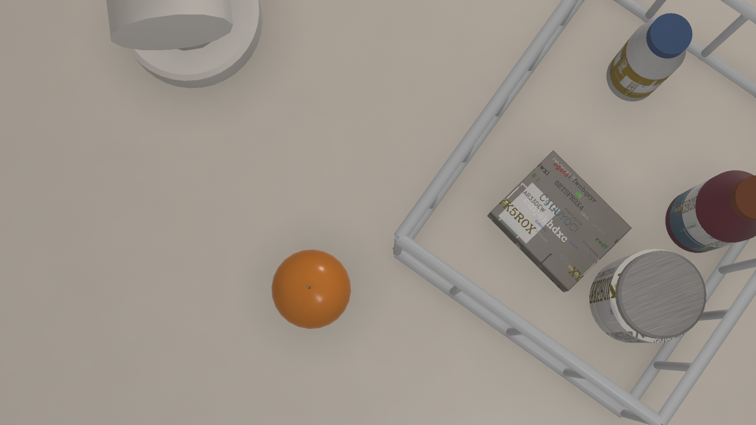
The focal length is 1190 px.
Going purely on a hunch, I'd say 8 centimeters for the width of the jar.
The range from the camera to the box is 93.5 centimeters.
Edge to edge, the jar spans 6.8 centimeters.
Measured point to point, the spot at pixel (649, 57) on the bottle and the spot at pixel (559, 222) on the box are 14.9 centimeters apart.
